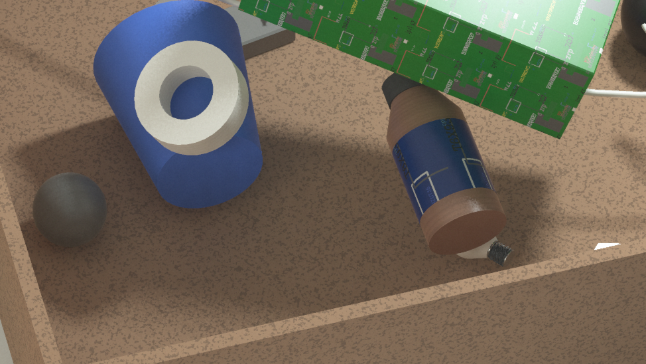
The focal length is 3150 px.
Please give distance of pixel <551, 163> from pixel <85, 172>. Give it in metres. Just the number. 0.3
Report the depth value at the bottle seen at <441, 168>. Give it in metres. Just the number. 1.8
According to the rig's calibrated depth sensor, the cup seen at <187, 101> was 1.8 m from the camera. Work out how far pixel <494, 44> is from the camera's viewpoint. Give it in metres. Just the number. 1.8
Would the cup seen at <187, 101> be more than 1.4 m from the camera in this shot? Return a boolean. True
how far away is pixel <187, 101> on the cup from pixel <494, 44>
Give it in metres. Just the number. 0.2
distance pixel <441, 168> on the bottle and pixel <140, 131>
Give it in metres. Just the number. 0.2
